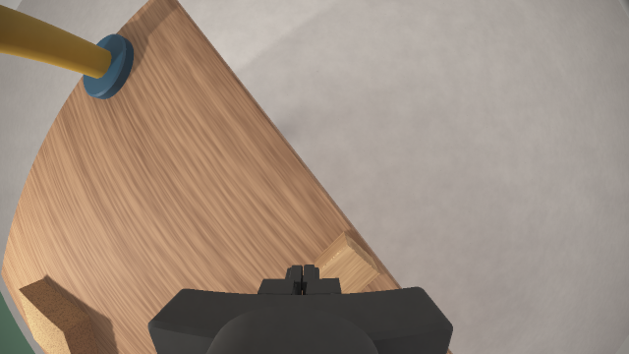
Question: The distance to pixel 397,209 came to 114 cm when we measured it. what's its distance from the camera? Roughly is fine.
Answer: 114 cm

